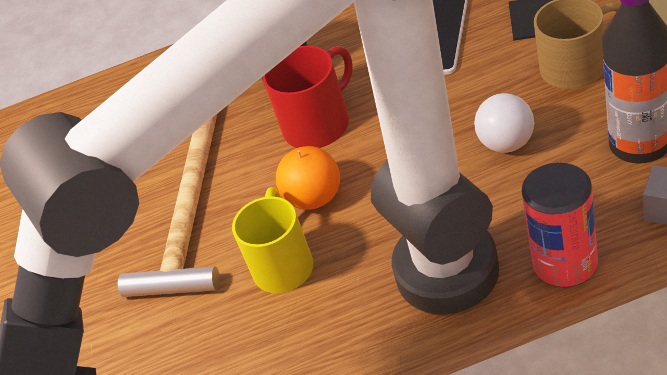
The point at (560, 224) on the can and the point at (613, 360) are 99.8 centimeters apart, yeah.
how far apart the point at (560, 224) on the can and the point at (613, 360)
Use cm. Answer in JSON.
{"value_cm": 99.8}
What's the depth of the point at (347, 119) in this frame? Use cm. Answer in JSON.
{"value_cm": 170.2}
